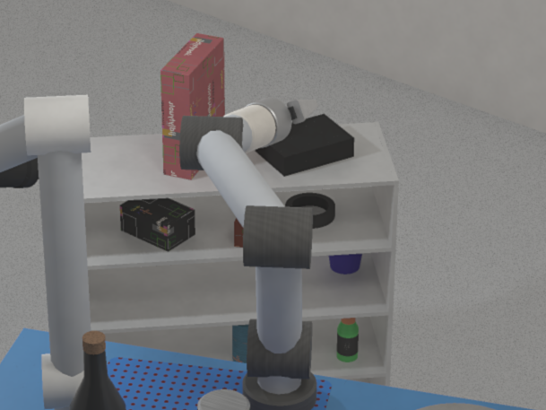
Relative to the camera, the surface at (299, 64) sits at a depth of 585 cm.
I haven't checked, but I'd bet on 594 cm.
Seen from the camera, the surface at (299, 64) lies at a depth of 585 cm.
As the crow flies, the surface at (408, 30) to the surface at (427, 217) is 79 cm.
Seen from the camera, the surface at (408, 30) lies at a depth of 564 cm.
